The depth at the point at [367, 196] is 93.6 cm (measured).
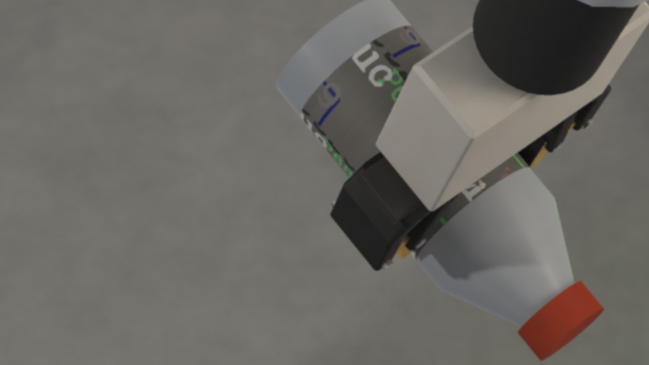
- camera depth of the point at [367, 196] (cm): 93.6
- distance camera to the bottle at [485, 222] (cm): 97.2
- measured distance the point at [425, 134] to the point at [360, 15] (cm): 12.1
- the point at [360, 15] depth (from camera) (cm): 99.7
